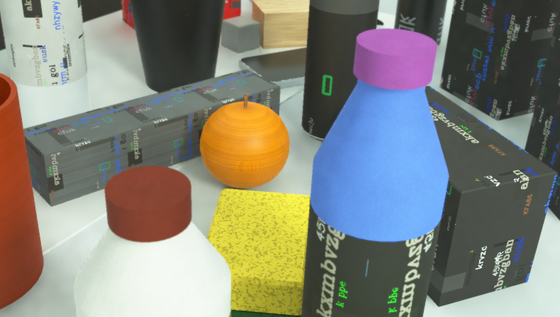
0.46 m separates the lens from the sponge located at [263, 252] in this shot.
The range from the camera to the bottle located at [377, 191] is 0.311 m.
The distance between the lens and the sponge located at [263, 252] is 0.46 m.
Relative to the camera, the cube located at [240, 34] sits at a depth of 0.855 m.
